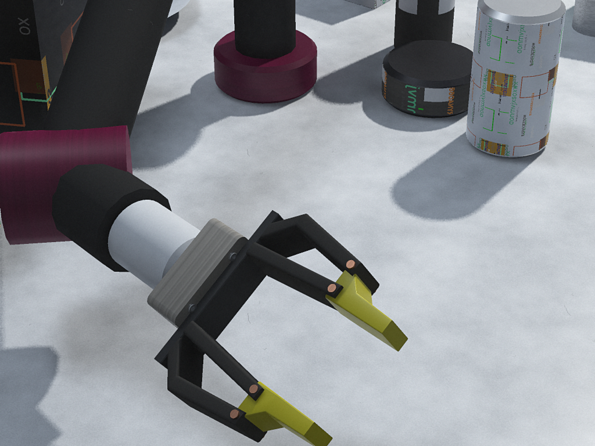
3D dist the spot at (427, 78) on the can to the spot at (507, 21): 12 cm
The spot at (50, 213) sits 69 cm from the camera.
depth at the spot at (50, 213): 69 cm
